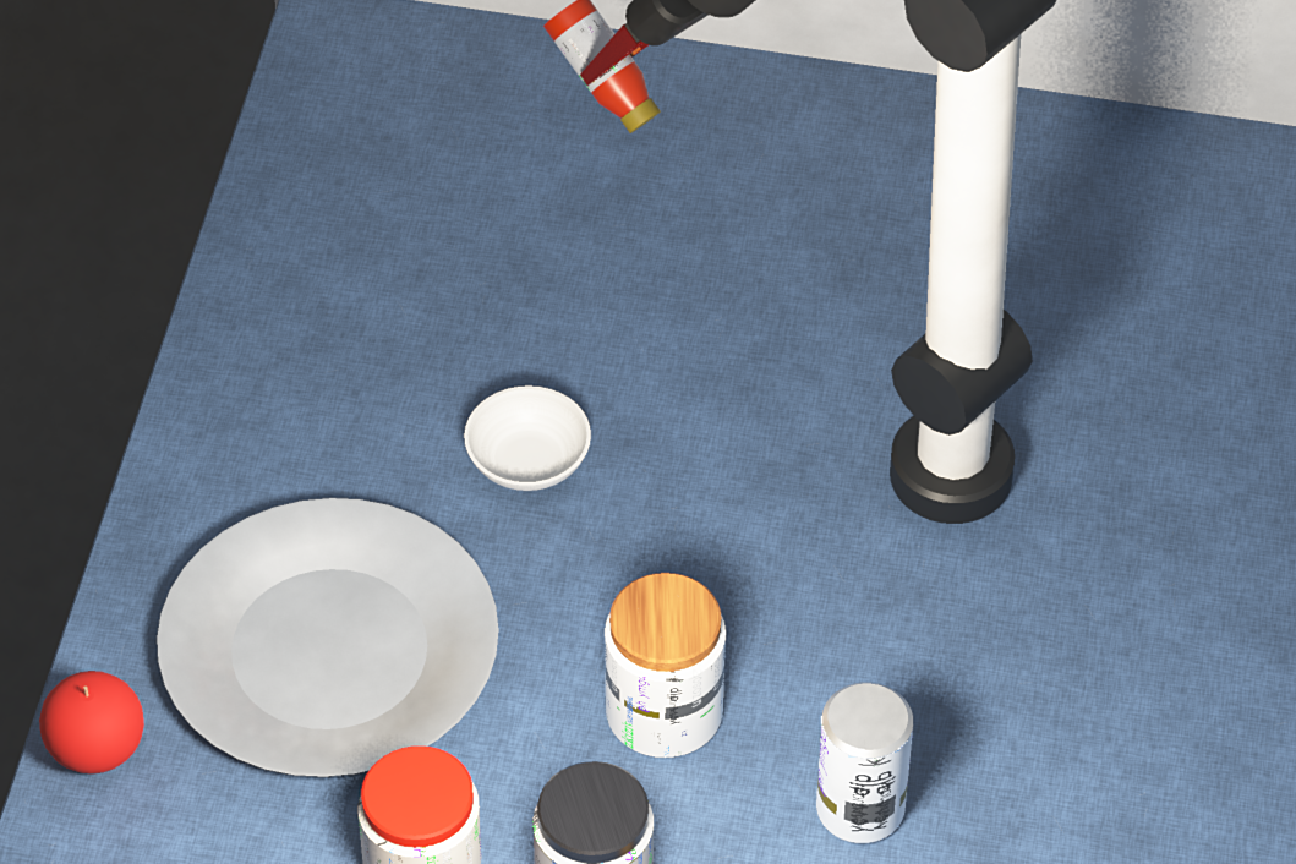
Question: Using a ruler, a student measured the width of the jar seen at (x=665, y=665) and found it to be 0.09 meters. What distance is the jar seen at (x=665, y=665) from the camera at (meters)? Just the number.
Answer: 3.16

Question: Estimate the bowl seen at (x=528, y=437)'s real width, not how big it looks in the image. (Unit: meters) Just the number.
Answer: 0.1

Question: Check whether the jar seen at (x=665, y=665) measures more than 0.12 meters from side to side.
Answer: No

